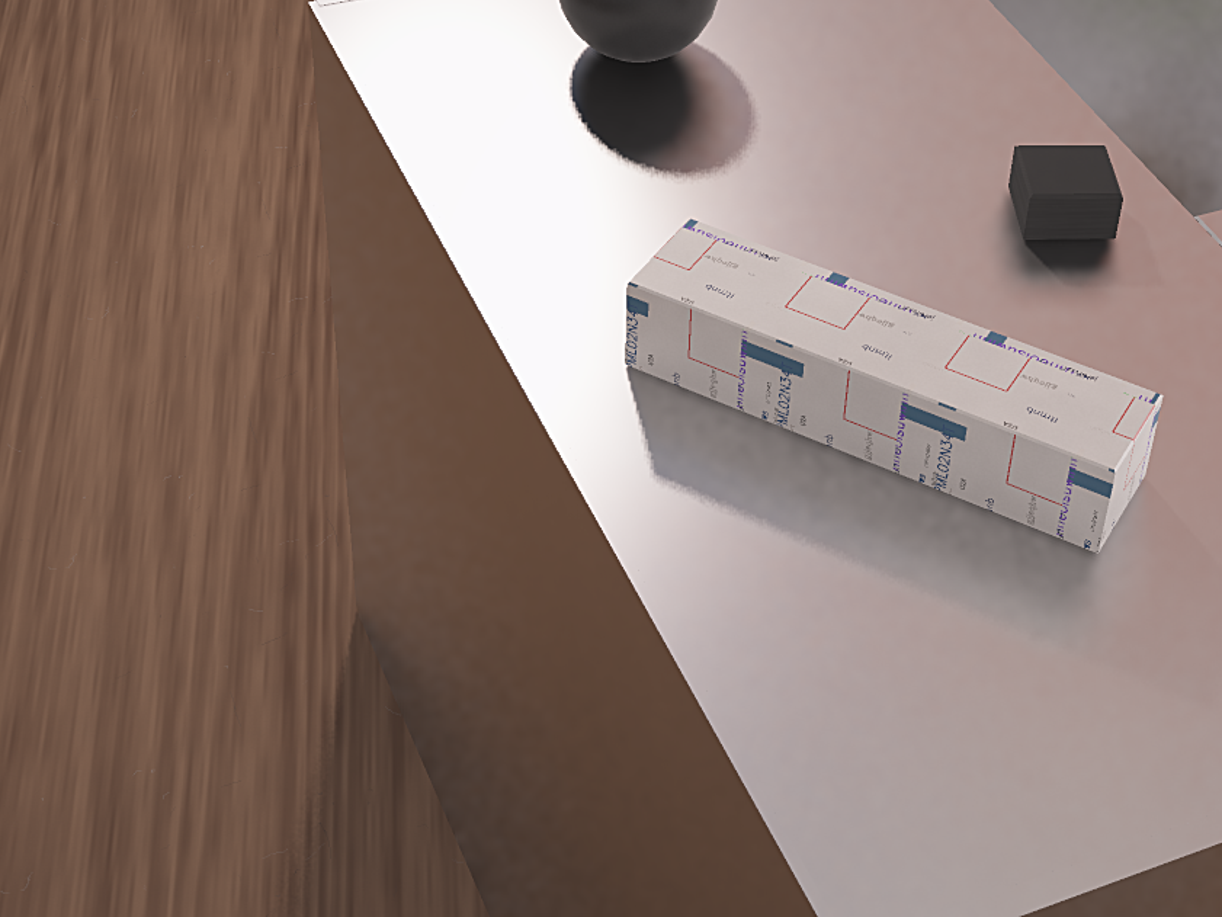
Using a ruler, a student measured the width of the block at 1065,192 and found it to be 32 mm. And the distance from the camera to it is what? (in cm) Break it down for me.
Real size = 3.2 cm (your figure)
Edges: (1010, 192), (1121, 192)
Apparent size = 1121 - 1010 = 111 px
Focal length ~ 2320 px
Depth = focal length * real size / apparent size = 2320 * 3.2 / 111 = 66.9 cm
